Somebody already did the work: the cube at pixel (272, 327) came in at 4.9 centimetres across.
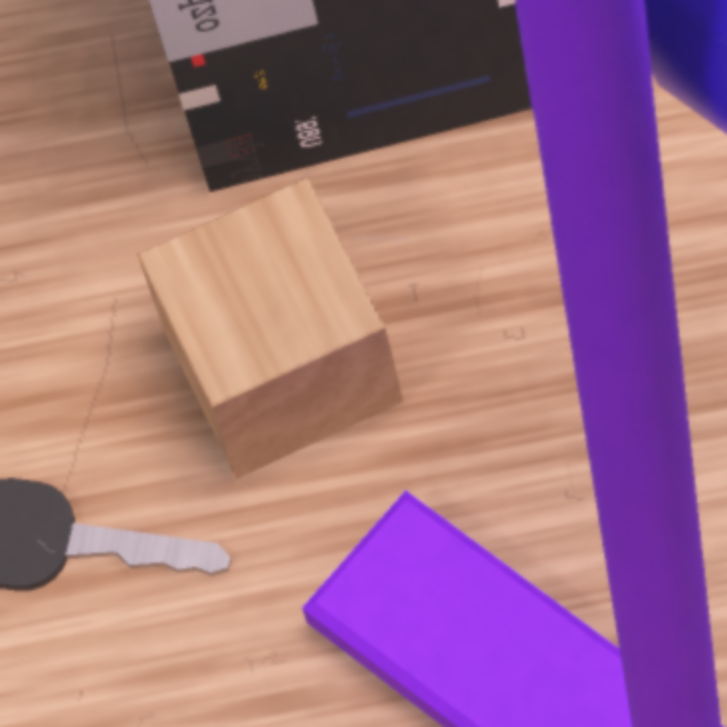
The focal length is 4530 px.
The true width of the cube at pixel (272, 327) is 4.9 centimetres.
